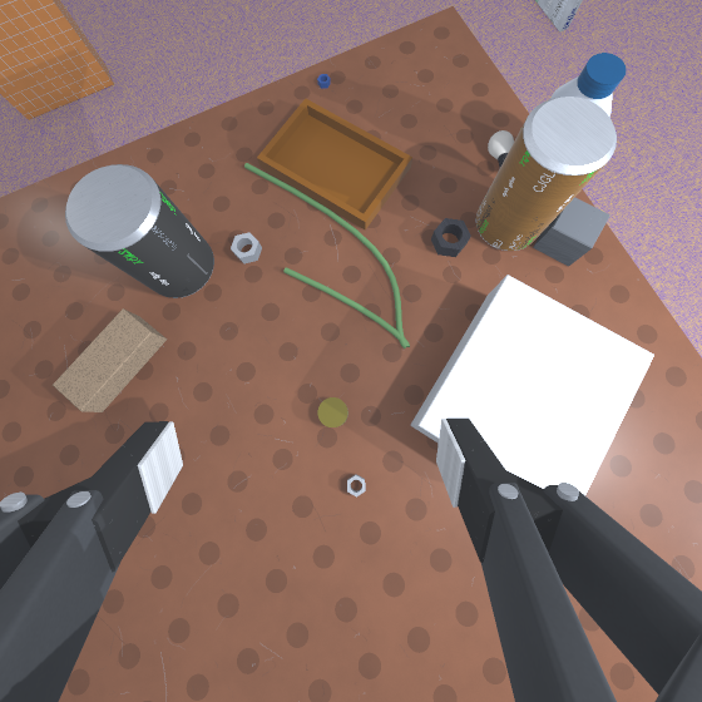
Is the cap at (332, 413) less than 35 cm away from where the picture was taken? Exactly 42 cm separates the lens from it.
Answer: No
